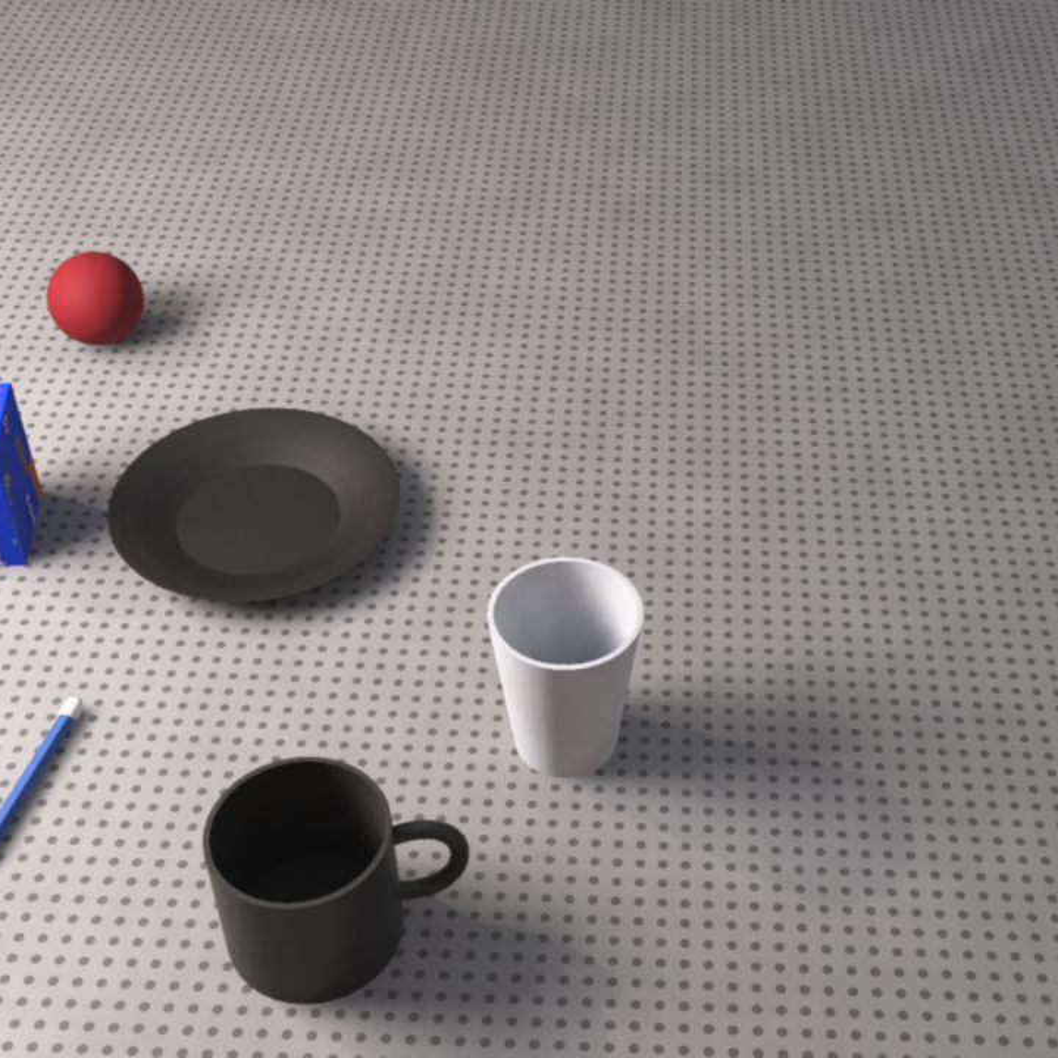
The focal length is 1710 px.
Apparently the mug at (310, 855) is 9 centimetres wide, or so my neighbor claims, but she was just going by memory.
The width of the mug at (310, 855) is 11 centimetres.
